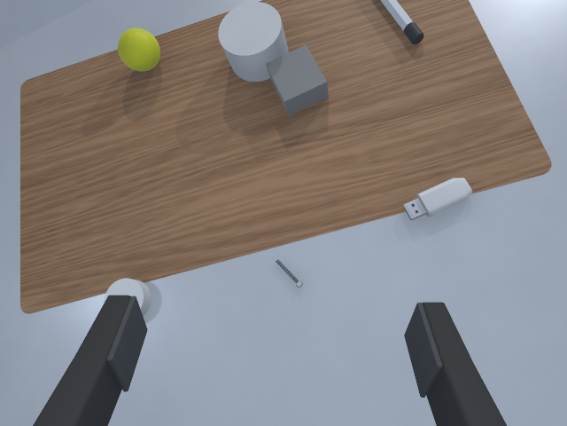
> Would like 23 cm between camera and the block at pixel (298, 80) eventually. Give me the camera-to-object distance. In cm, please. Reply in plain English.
The depth is 30.2 cm.
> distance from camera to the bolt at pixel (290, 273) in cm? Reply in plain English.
About 27.6 cm from the camera.
